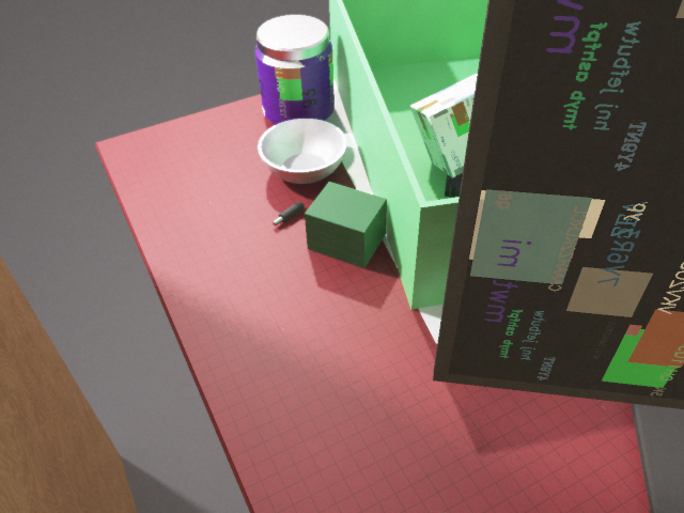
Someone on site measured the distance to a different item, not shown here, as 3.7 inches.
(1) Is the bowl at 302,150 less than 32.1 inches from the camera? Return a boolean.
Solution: true
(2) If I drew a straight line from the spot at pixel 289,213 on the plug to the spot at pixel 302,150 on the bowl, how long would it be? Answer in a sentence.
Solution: The segment joining the spot at pixel 289,213 on the plug and the spot at pixel 302,150 on the bowl has a length of 4.2 inches.
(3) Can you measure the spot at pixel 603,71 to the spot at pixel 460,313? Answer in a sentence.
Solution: Measured in 3D, the distance from the spot at pixel 603,71 to the spot at pixel 460,313 is 6.2 inches.
